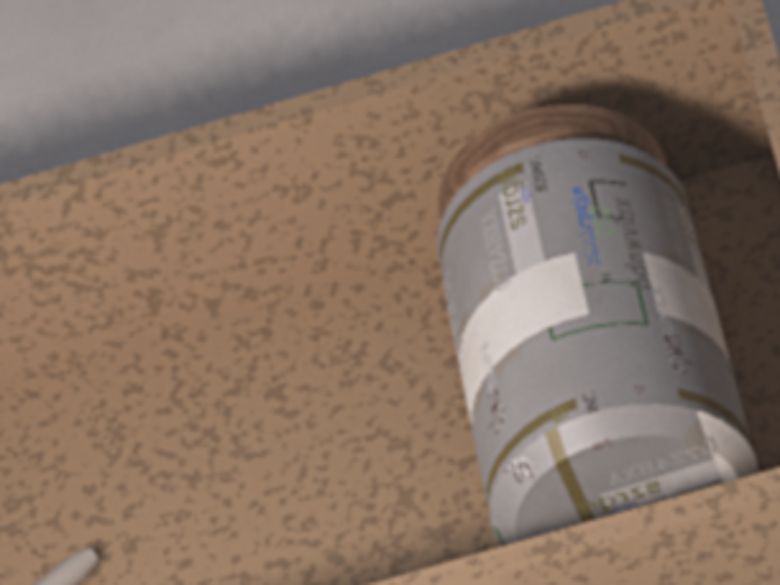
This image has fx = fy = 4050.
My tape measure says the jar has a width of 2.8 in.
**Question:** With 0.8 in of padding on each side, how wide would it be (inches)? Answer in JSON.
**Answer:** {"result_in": 4.4}

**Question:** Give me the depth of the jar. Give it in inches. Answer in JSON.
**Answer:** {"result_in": 42.7}

